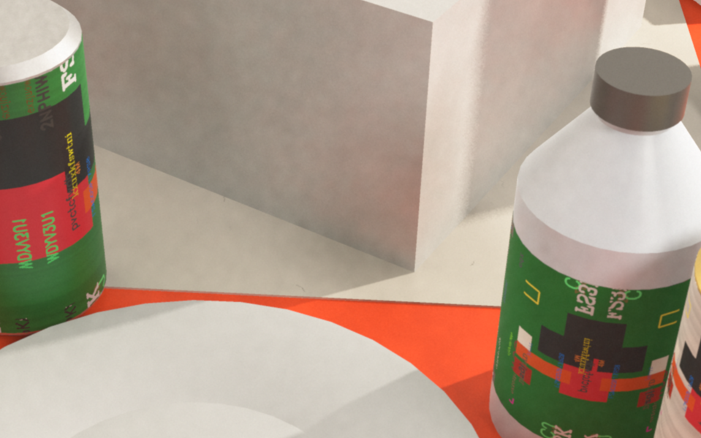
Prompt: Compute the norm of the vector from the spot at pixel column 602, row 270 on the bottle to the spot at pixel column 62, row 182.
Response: approximately 20.2 centimetres

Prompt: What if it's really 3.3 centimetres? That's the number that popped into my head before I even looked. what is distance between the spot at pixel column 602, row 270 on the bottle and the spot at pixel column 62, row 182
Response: approximately 20.2 centimetres

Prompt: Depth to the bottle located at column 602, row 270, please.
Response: approximately 42.9 centimetres

